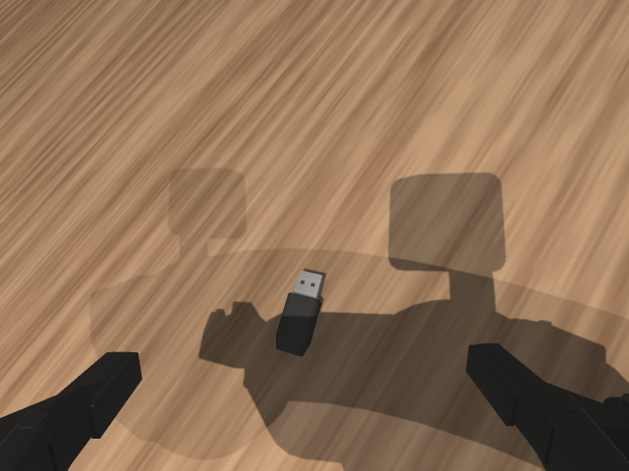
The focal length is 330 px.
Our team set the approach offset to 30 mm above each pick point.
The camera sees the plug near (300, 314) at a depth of 152 mm.
